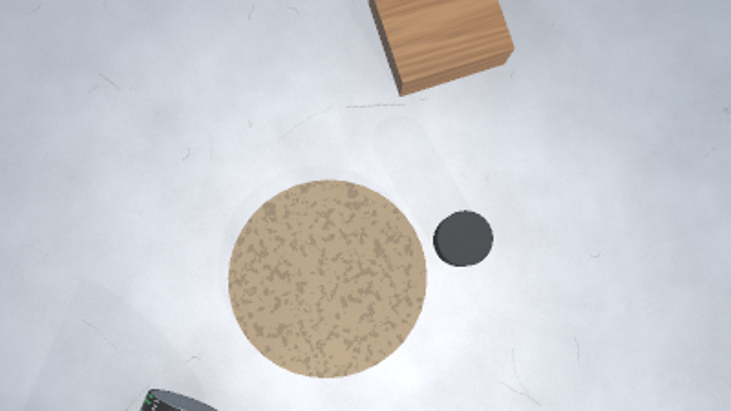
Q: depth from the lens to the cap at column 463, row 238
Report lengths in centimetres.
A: 39.4 cm
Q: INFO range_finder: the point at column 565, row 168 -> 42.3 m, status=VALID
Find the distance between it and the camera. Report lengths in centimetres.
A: Roughly 42.3 cm. The 42.3 m figure must have the wrong number or unit.
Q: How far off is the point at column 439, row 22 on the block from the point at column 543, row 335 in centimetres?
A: 14.9 cm
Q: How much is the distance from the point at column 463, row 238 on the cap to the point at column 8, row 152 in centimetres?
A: 20.4 cm
